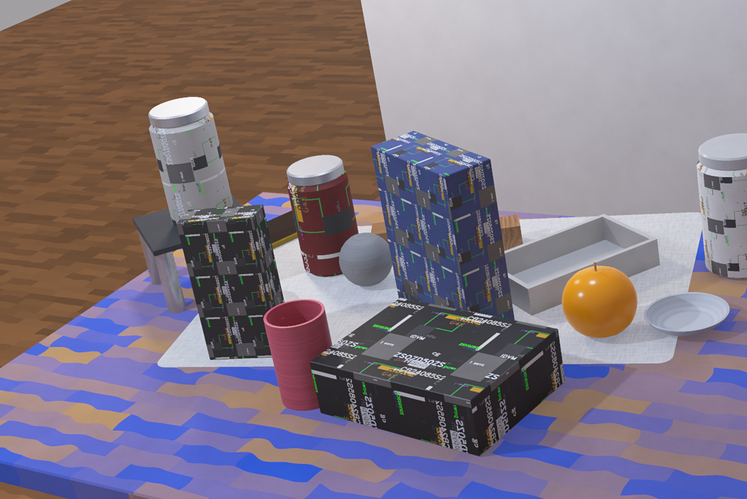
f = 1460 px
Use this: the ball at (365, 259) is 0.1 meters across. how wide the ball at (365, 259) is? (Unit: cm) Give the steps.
Real span = 10.0 cm, as given
There's nothing to calculate: the width is 10.0 cm.
